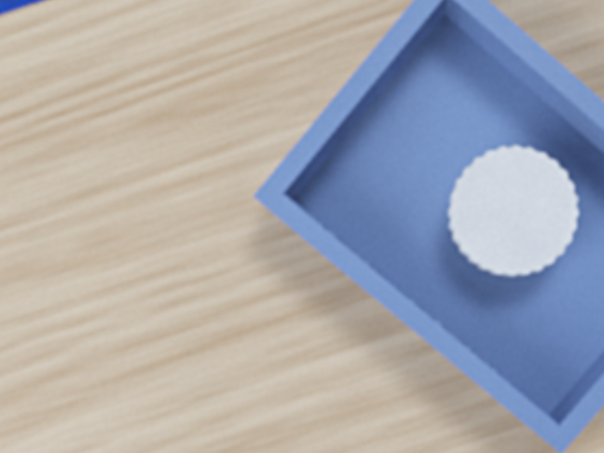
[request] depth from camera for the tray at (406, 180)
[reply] Maybe 296 millimetres.
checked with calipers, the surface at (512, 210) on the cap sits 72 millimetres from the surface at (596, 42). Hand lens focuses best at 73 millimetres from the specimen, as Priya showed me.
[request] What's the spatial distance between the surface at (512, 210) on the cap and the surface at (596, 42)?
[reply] It comes to 72 millimetres.
